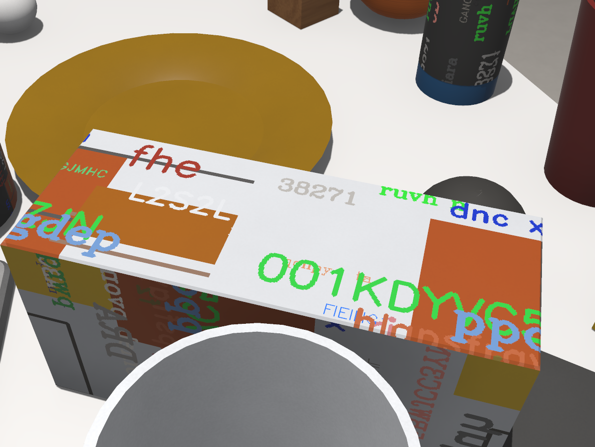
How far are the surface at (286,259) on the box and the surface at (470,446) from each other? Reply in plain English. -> Roughly 3.6 inches in a straight line.
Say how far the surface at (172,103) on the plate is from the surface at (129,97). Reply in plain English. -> Estimated: 1.1 inches.
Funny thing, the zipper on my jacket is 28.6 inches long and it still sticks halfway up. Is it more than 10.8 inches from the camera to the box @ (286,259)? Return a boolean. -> False
